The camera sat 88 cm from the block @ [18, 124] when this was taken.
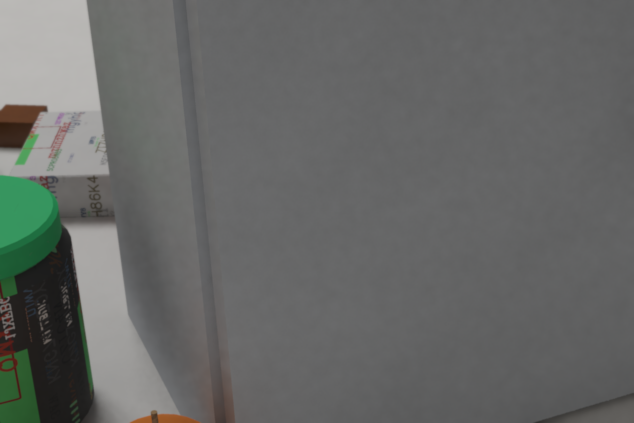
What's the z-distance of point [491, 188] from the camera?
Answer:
Around 54 cm.
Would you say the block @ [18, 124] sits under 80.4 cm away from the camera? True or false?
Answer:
False.
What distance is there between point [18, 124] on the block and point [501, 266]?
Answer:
Around 42.6 cm.
